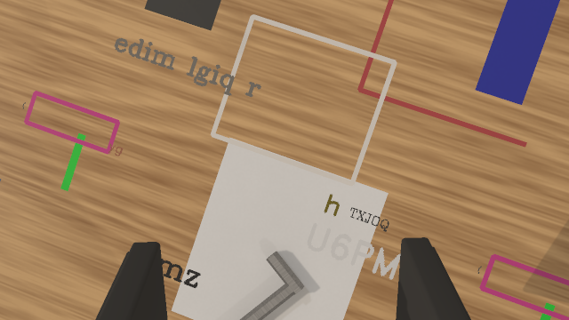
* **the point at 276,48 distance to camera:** 18.8 cm.
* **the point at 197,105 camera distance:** 19.2 cm.
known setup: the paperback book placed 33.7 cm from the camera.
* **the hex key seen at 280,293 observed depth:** 18.5 cm.
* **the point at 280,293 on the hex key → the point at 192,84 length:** 7.5 cm.
